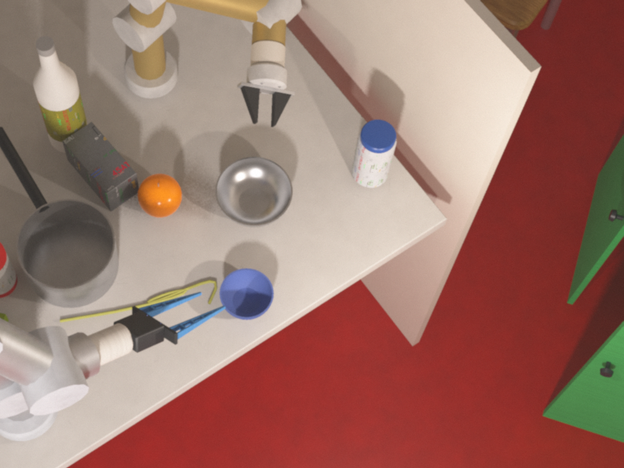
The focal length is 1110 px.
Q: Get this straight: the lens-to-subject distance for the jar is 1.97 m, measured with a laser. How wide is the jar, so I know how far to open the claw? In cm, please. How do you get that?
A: Depth ≈ 197.0 cm (as stated)
Edges: (356, 149), (392, 157)
Span in the image = √((392 − 356)² + (157 − 149)²) = 37 px
Physical span = depth × span in the image ÷ focal length = 197.0 × 37 ÷ 1110 = 6.6 cm
